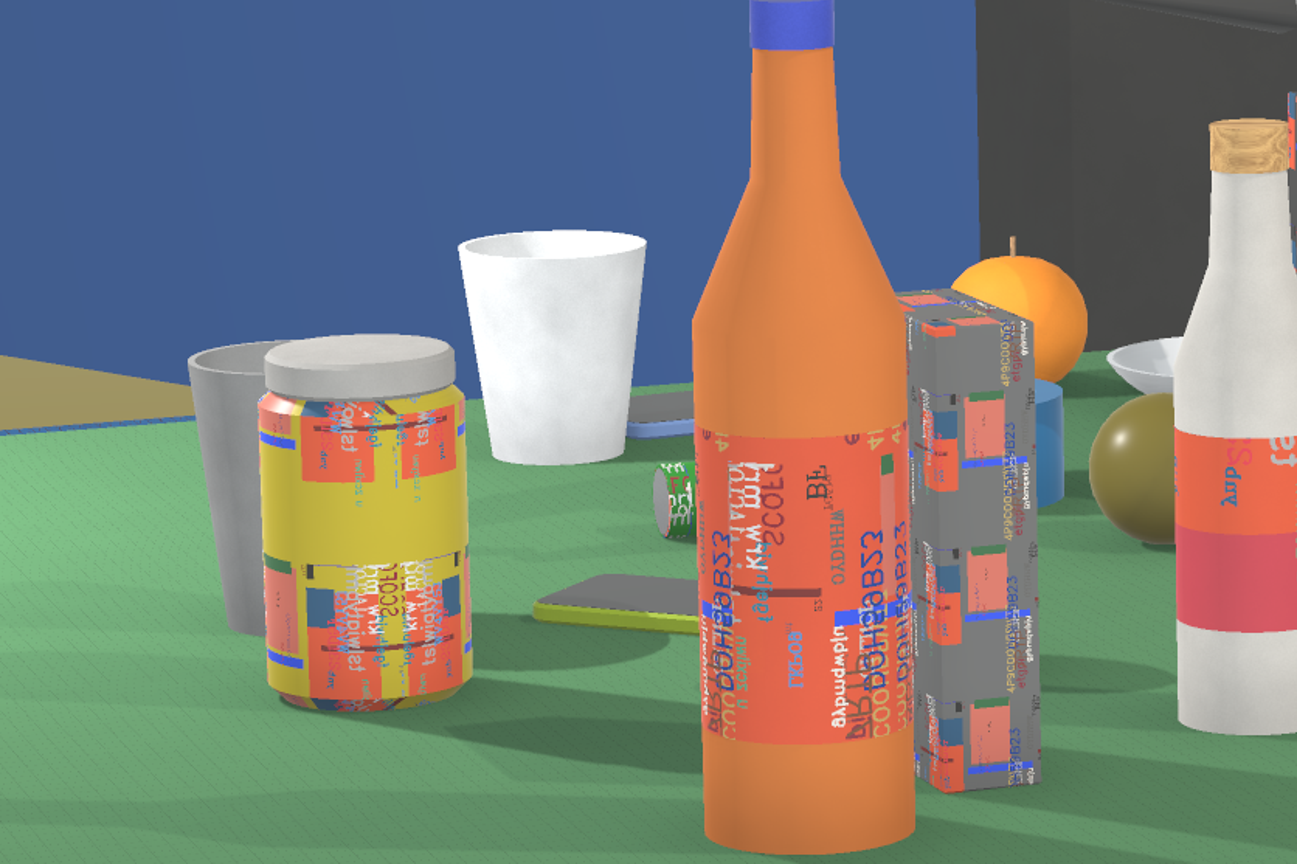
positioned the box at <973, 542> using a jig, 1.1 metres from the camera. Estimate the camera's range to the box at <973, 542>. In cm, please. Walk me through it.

Depth ≈ 110.0 cm (as stated)
No estimate is needed, so the answer is 110.0 cm.
